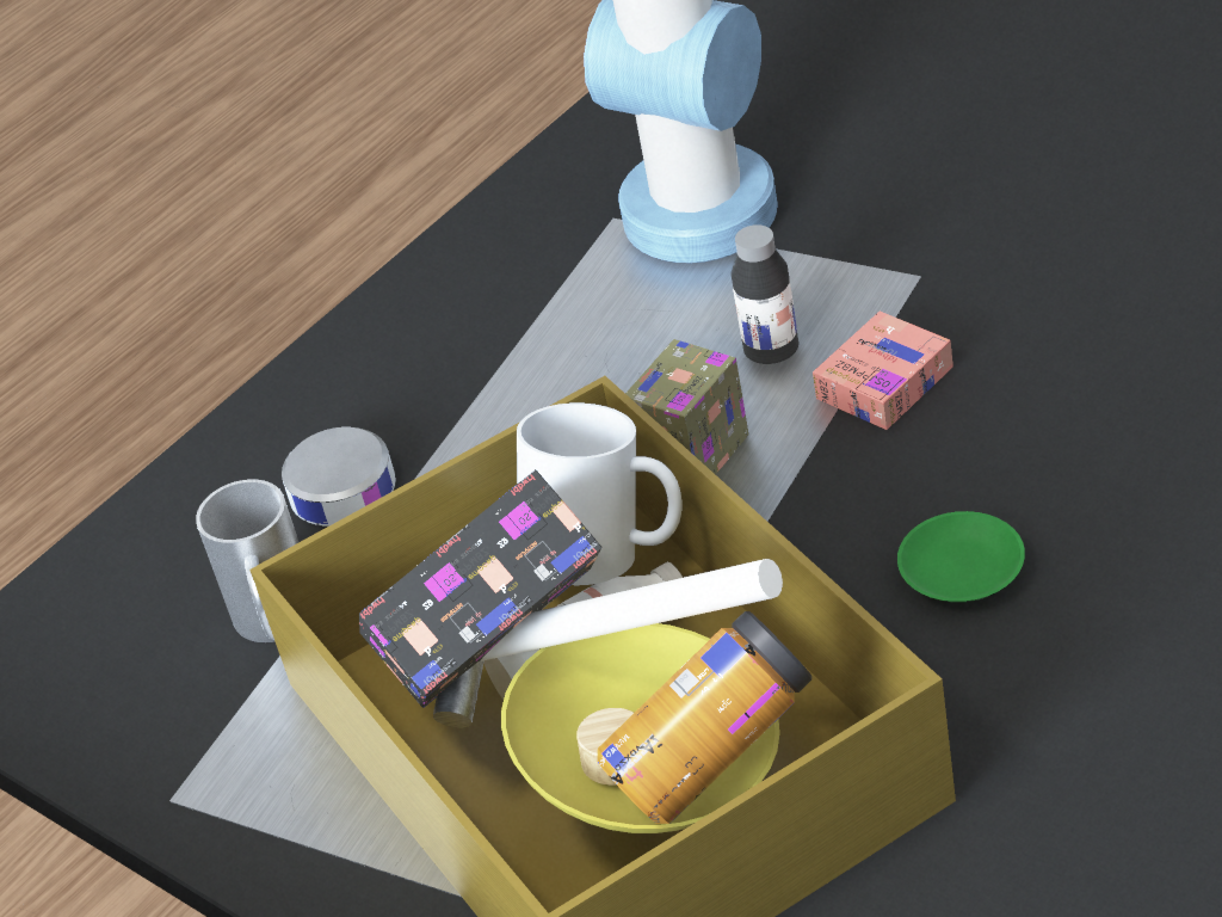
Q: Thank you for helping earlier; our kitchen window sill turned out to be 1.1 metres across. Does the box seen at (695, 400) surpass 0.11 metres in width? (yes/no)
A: No
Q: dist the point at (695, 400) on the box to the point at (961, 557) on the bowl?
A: About 0.23 metres
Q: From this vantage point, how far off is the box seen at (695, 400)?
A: About 1.96 metres
